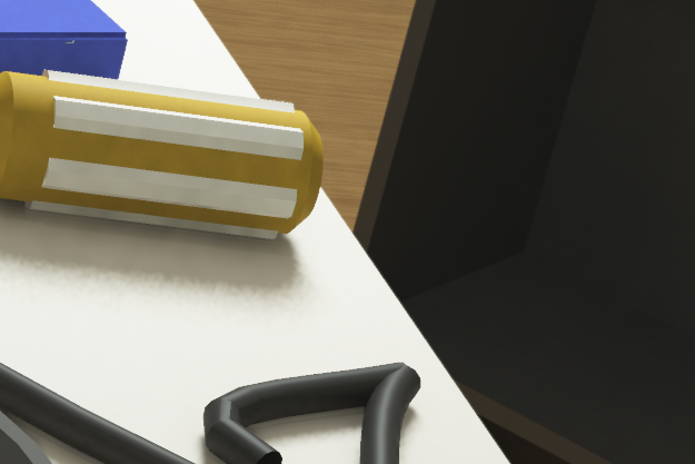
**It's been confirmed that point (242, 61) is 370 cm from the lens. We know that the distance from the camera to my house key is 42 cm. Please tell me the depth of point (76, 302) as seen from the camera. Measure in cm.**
88 cm

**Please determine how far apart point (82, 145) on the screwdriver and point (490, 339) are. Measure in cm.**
155 cm

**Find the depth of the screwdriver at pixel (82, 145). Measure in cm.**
90 cm

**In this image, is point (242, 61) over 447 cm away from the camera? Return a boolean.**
false

